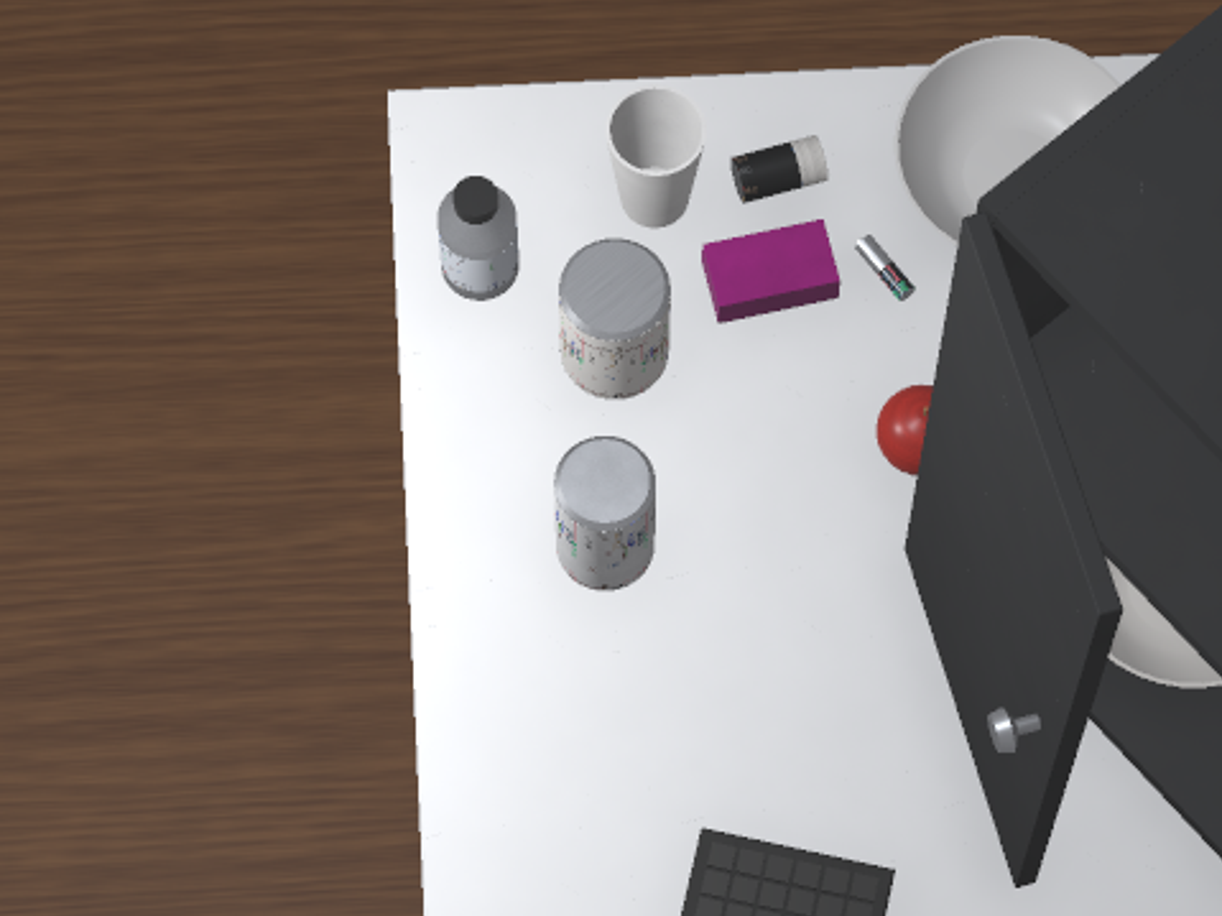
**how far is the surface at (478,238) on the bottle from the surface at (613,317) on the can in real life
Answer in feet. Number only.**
0.4

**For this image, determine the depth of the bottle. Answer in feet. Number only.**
9.6

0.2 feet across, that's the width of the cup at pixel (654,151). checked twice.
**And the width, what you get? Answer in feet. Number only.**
0.2

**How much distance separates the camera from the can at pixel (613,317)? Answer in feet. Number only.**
9.4

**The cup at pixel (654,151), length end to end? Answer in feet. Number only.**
0.3

